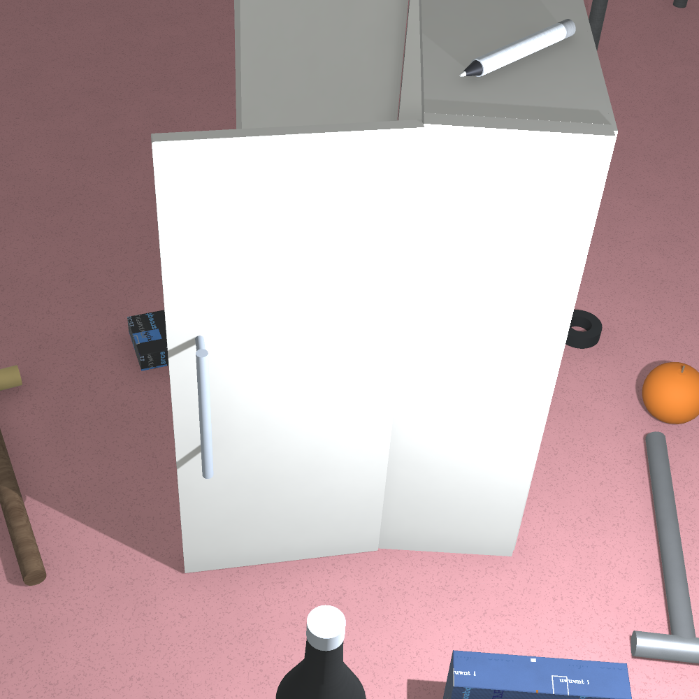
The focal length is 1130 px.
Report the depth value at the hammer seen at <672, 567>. Around 1.264 metres
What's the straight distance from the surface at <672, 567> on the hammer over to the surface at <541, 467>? Around 0.206 metres
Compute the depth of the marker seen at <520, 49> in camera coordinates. Around 0.989 metres
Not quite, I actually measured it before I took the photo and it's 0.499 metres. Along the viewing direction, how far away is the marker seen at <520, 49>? 0.499 metres
